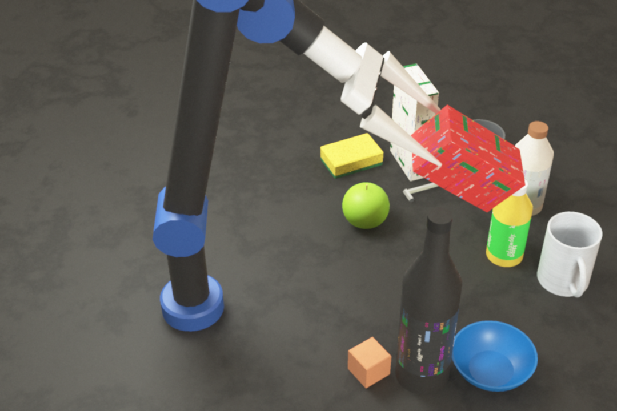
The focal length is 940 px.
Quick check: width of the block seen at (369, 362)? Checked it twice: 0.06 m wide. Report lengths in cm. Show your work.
Real size ≈ 6.0 cm, as given
So the width is 6.0 cm.
